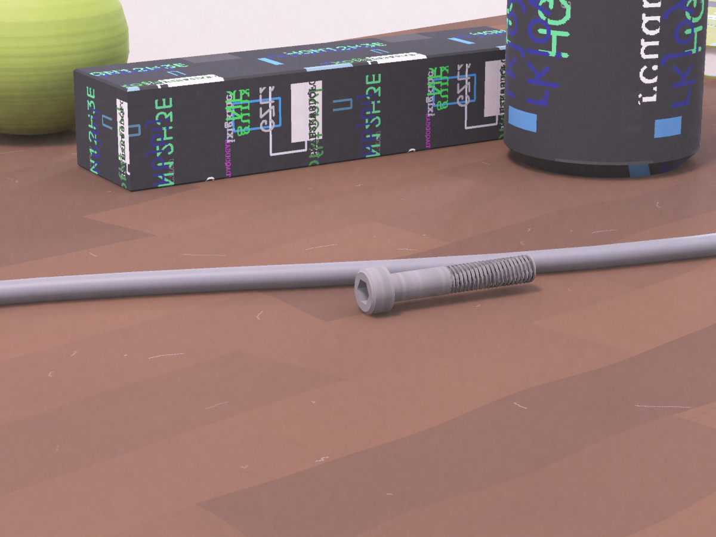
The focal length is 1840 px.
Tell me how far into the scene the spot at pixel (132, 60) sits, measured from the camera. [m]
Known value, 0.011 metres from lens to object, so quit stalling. That 0.011 metres doesn't fit this picture. I'd estimate 3.261 metres.
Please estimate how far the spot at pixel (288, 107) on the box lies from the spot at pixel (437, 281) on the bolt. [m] 0.165 metres.
